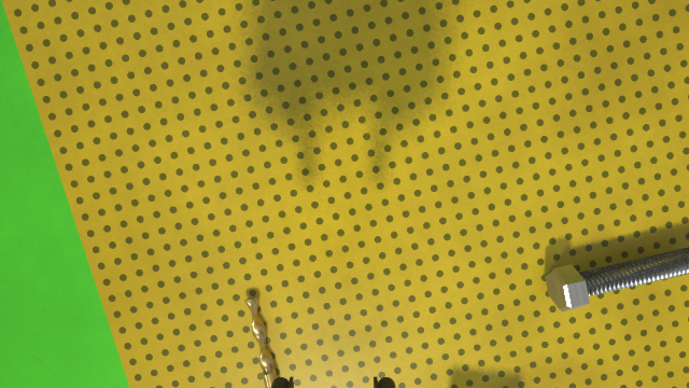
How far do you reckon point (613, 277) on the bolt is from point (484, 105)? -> about 10 centimetres
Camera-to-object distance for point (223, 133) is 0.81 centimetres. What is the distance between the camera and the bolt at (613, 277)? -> about 18.9 centimetres
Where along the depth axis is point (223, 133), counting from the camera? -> 0.81 centimetres can't be right. It looks like about 19.5 centimetres.
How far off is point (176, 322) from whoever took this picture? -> about 20 centimetres
